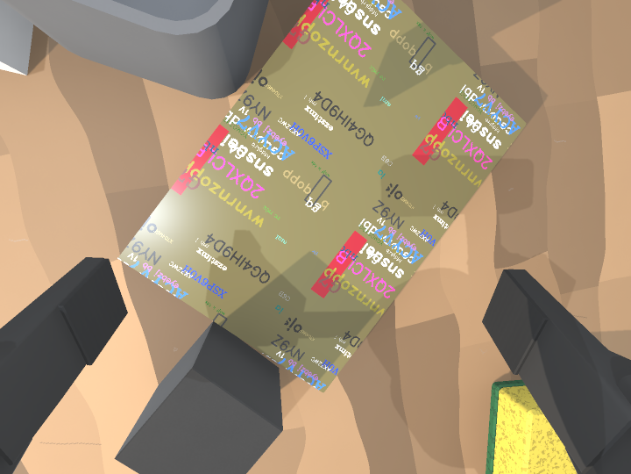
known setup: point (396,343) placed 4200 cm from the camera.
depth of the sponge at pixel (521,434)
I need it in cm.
19.1 cm
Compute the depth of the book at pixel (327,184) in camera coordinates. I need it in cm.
17 cm
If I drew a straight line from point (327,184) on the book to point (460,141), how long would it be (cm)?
7.8 cm
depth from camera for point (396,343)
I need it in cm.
It looks closer to 20.5 cm, so I'd double-check that 4200 cm.
